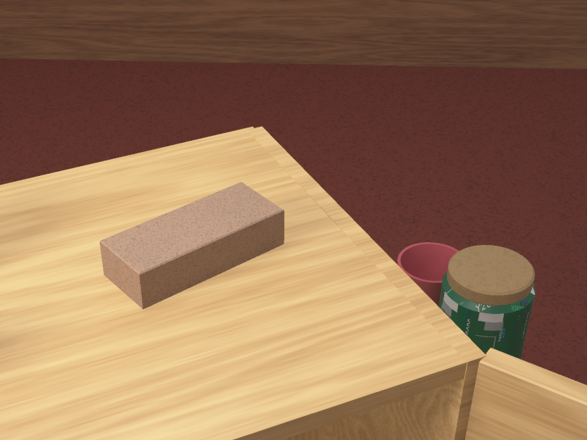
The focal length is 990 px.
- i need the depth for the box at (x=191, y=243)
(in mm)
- The box at (x=191, y=243) is at a depth of 557 mm.
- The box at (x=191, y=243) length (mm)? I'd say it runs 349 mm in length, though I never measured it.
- The span of the box at (x=191, y=243) along its longest direction is 109 mm.
